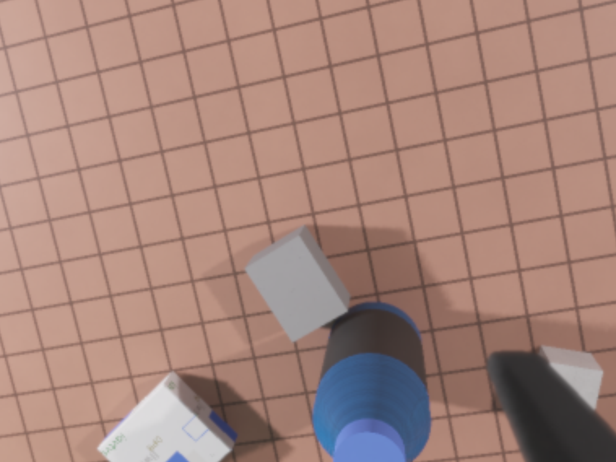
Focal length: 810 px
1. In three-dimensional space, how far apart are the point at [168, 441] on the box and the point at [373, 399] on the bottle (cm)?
17.6 centimeters
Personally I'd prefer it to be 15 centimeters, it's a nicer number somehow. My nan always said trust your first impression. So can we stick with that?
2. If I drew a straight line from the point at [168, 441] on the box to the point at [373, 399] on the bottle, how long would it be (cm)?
17.6 centimeters
